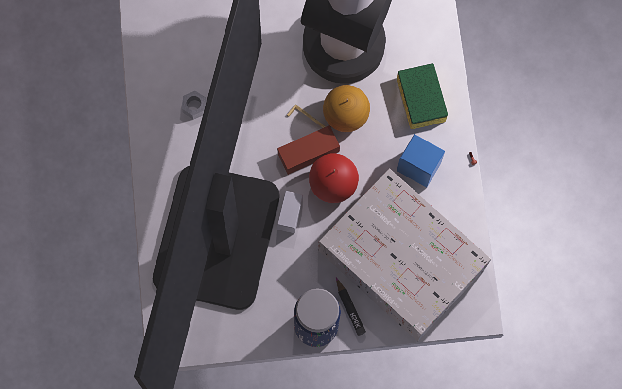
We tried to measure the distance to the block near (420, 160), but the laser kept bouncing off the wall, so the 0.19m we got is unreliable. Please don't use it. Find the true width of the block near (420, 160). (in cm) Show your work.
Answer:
Depth ≈ 224.4 cm
Edge pixels: (404, 151), (437, 170)
Apparent span = √((437 - 404)² + (170 - 151)²) = 38 px
Focal length ≈ 1400 px
True span = depth × apparent span / focal length = 224.4 × 38 / 1400 = 6.1 cm
